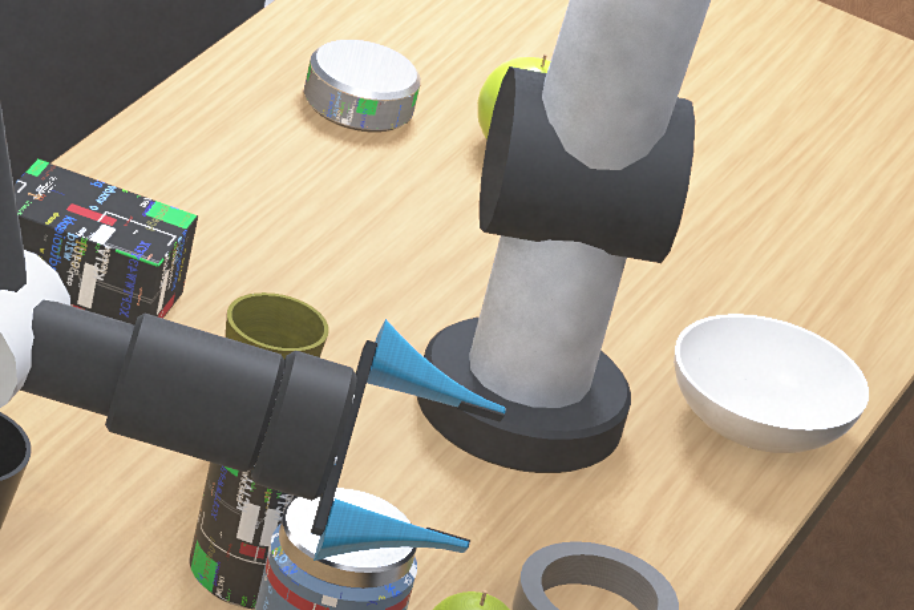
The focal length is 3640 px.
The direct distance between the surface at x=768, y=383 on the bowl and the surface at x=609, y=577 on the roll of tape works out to 0.3 metres.
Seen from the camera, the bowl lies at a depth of 2.58 metres.
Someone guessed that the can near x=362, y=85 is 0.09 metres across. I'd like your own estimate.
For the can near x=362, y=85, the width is 0.08 metres.
